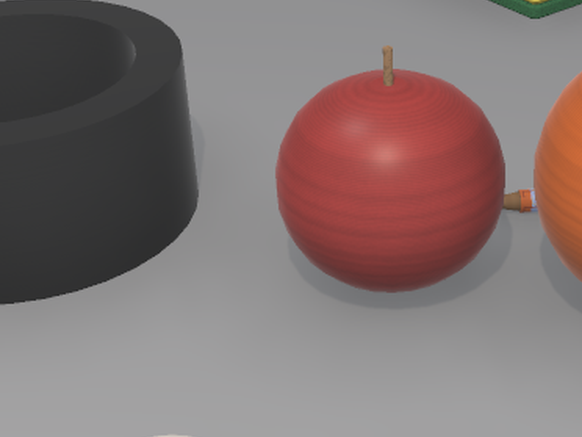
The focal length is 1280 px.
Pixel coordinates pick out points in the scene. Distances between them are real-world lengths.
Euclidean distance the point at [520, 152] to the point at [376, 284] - 10.4 cm
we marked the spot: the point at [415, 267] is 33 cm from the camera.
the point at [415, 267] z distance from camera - 33 cm
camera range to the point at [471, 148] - 32.7 cm
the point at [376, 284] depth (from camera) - 33.7 cm
